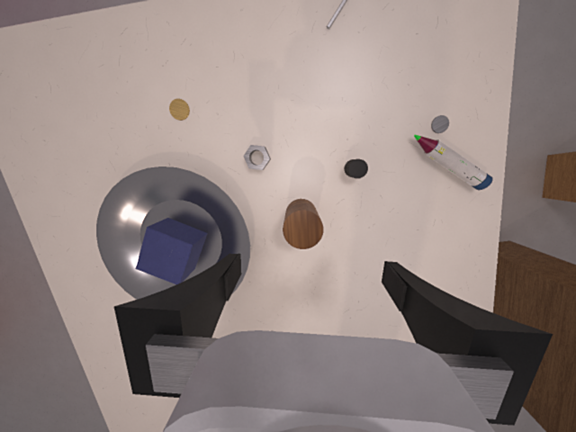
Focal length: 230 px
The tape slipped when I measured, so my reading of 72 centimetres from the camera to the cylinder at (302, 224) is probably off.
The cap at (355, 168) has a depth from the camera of 24 centimetres.
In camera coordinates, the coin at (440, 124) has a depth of 25 centimetres.
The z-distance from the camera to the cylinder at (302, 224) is 21 centimetres.
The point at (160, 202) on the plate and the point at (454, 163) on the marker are 34 centimetres apart.
